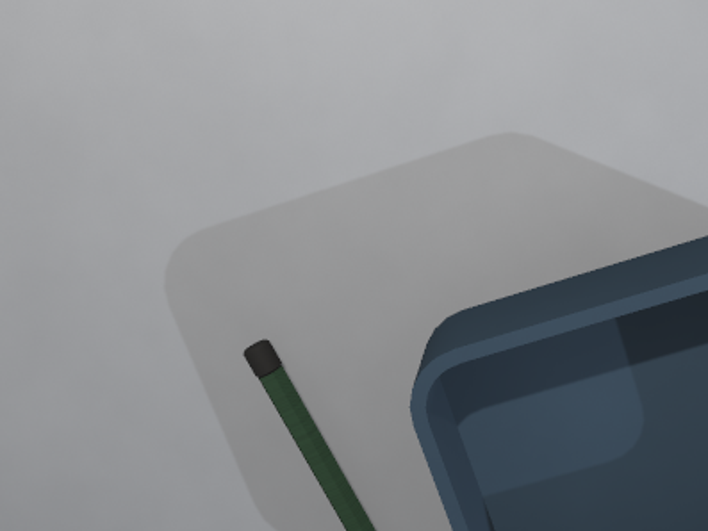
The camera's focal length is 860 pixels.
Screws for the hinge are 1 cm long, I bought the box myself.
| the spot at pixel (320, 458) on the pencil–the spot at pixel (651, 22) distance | 20.2 cm. |
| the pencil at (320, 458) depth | 33.7 cm. |
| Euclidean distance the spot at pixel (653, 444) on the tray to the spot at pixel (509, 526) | 6.6 cm. |
